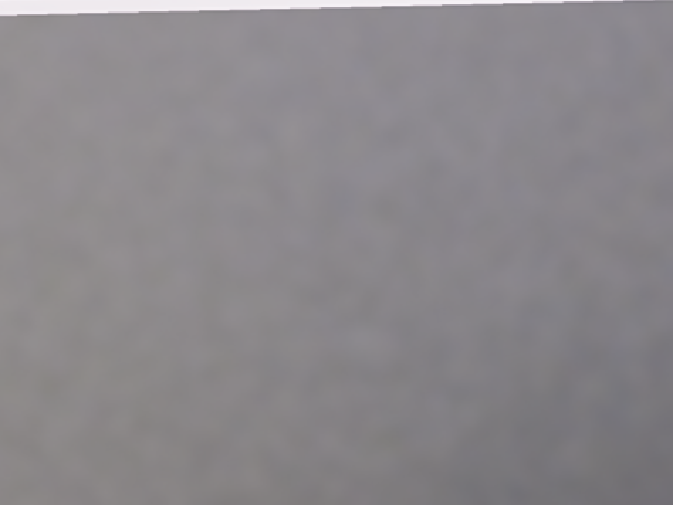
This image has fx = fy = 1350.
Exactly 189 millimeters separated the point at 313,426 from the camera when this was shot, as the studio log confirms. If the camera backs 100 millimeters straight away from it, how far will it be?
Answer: 289 millimeters.
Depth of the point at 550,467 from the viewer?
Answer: 203 millimeters.
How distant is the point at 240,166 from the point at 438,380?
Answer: 45 millimeters.
